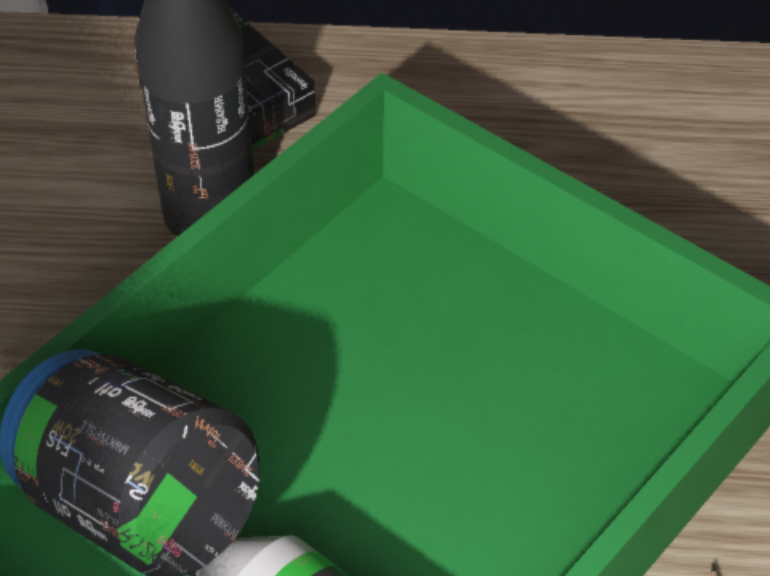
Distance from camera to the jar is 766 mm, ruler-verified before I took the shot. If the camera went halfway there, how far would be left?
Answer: 383 mm.
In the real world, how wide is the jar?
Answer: 94 mm.
